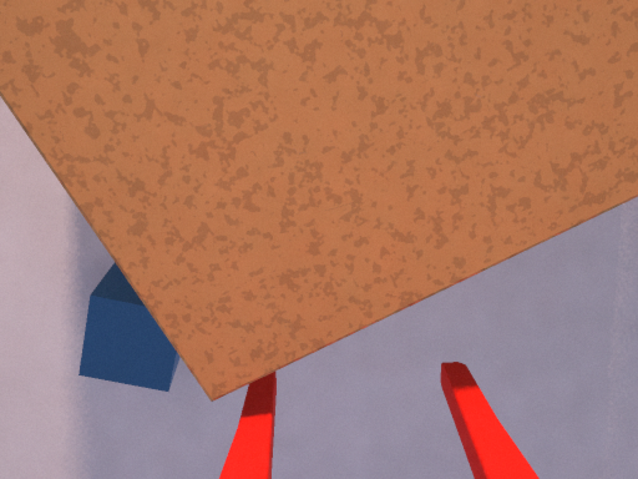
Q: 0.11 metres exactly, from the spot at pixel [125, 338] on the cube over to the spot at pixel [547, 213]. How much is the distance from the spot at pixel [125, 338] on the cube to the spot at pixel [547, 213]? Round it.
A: 0.11 metres
